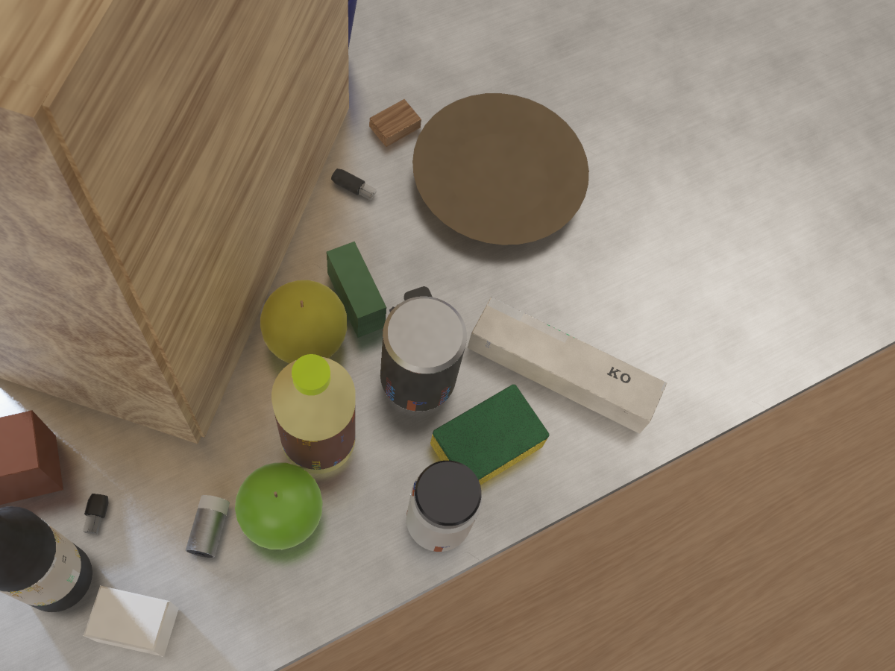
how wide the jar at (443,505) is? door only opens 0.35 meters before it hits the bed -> Approximately 0.058 meters
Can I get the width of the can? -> Approximately 0.07 meters
